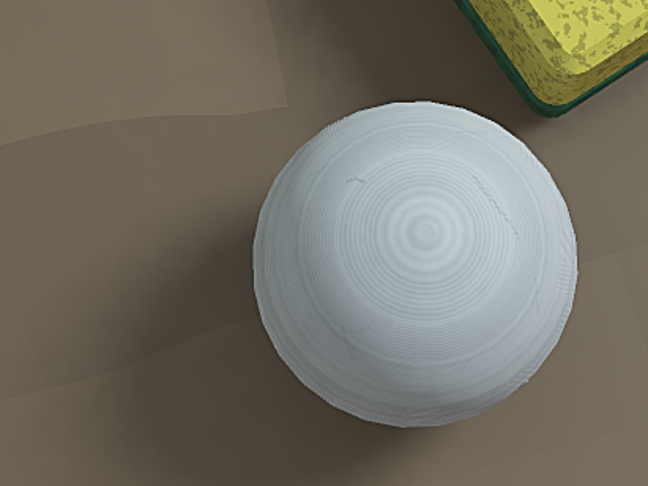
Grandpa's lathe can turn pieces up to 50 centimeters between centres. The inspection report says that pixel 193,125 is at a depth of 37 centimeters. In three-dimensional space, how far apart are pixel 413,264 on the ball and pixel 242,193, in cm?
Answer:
5.9
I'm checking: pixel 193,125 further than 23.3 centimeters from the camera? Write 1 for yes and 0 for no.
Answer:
1
